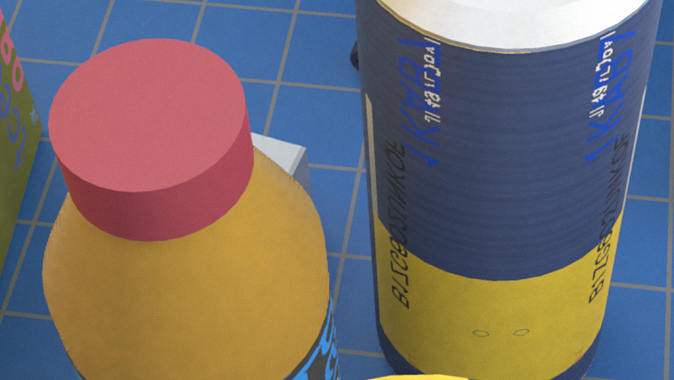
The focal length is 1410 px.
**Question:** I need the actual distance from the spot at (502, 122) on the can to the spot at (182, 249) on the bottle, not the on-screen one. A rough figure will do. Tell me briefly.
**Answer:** Just about 6 centimeters.

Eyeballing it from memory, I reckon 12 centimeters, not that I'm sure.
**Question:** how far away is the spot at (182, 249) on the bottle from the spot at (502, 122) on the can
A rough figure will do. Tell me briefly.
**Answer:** My estimate is 6 centimeters.

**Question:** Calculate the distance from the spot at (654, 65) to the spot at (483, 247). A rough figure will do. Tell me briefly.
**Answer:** 14 centimeters

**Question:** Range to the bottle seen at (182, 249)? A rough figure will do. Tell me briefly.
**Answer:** It's 22 centimeters away.

